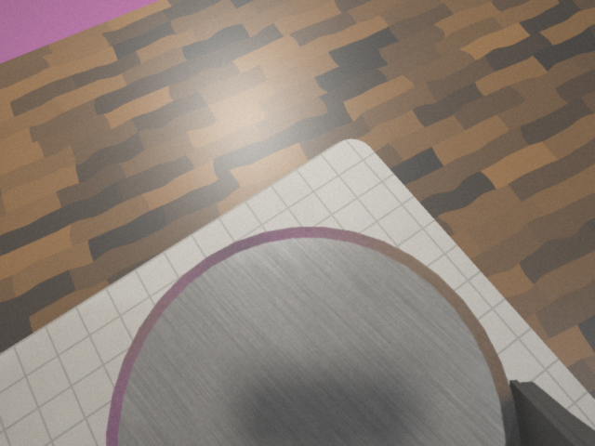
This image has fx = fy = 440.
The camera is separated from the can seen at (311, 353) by 79 mm.
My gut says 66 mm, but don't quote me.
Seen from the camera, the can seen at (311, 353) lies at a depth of 79 mm.
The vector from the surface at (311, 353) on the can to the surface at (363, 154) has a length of 155 mm.
